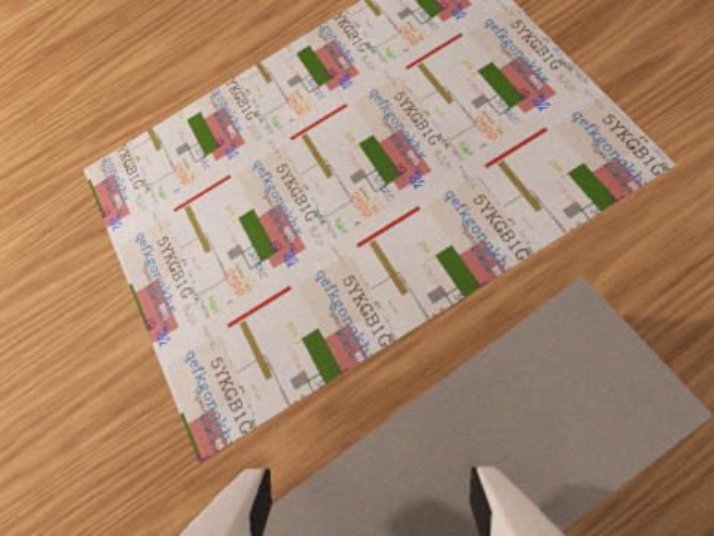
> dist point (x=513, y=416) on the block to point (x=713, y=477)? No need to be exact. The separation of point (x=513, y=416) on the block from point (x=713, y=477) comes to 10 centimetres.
10 centimetres
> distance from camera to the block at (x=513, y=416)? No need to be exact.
about 13 centimetres
